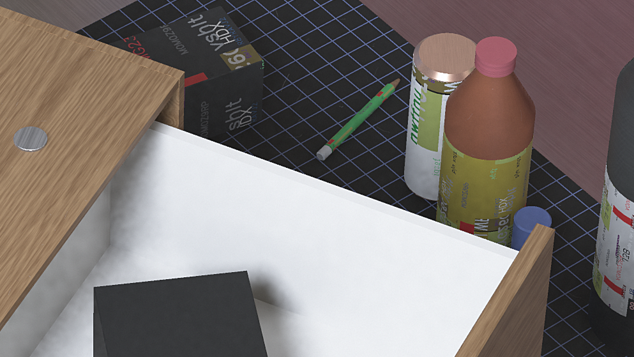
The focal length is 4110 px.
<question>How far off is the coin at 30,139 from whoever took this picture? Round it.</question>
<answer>Looks like 2.5 m.</answer>
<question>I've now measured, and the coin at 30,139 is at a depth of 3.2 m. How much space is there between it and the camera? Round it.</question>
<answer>According to the information above, 3.2 m.</answer>
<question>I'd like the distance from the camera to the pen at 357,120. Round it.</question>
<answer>The depth is 4.1 m.</answer>
